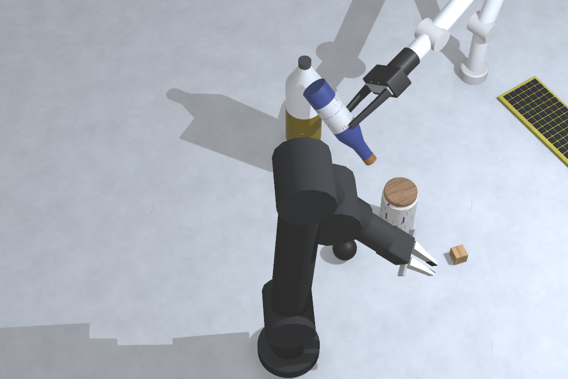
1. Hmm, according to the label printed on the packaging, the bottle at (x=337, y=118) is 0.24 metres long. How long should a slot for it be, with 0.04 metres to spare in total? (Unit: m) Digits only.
0.28
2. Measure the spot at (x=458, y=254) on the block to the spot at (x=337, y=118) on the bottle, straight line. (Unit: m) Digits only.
0.42
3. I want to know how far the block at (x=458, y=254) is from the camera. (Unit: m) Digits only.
2.42
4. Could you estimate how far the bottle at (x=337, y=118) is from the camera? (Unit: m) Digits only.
2.35
